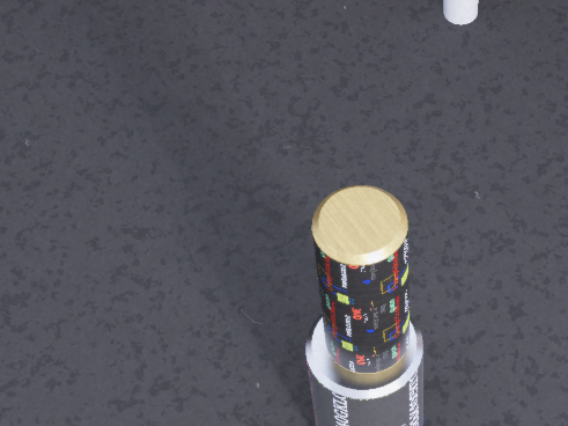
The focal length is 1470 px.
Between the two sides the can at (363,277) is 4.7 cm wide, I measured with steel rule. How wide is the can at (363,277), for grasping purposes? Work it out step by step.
True span = 4.7 cm, as given
So the width is 4.7 cm.
